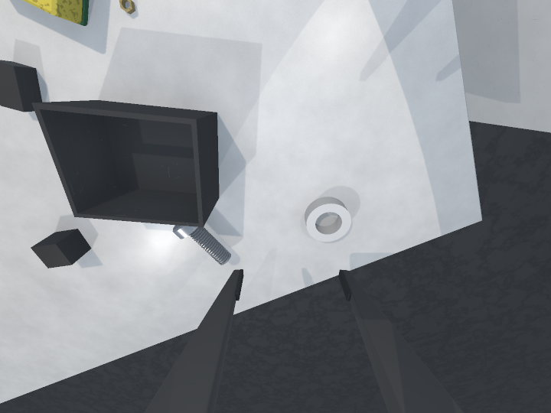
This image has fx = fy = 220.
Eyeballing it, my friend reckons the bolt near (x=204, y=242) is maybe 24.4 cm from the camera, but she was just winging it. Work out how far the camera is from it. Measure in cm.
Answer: ~26.9 cm
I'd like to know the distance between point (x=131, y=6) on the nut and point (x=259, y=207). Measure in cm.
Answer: ~21.8 cm
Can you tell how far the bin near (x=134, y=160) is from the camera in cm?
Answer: ~24.7 cm
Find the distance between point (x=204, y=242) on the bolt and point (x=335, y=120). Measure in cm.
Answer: ~20.5 cm
